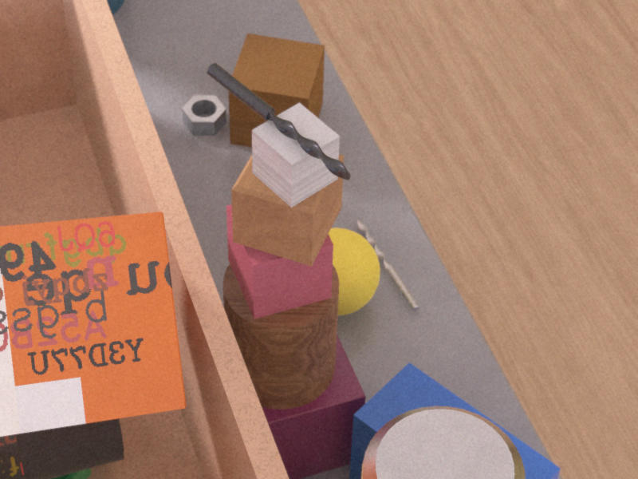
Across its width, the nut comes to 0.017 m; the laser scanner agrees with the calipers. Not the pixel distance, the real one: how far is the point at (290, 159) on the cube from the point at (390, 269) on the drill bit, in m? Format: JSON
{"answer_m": 0.166}
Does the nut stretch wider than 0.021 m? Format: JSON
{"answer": false}
